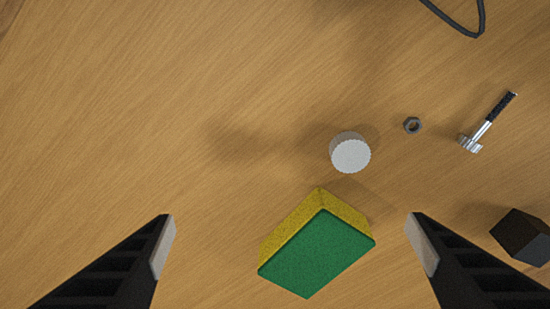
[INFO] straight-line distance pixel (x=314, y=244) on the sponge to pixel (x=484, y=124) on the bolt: 6.8 in
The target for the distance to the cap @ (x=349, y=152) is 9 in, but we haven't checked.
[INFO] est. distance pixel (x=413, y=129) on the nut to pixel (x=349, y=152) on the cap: 2.4 in
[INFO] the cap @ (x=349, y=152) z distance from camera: 9.8 in
